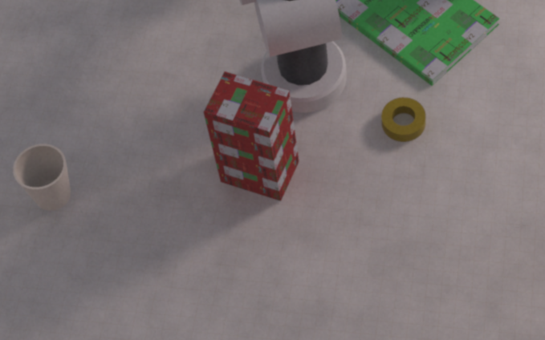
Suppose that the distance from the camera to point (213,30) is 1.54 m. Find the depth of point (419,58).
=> 1.48 m
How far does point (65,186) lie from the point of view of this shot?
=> 1.41 m
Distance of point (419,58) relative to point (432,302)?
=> 0.3 m
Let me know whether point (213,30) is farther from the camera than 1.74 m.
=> no
